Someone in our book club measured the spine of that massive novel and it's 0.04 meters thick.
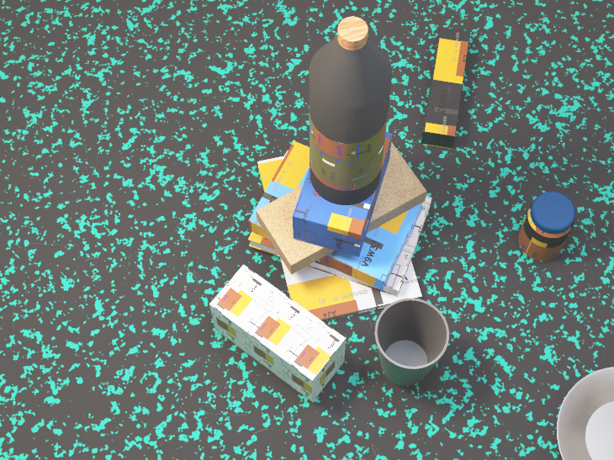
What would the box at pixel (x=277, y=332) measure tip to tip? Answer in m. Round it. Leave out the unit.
0.17
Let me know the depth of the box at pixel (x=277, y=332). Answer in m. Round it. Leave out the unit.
1.36
